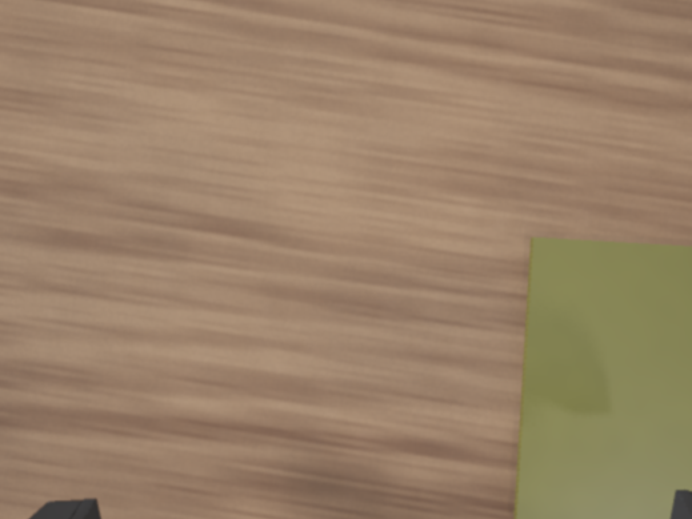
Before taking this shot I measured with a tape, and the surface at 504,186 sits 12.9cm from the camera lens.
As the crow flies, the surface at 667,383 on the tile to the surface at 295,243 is 8cm.
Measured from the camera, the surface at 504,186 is 12.9cm away.
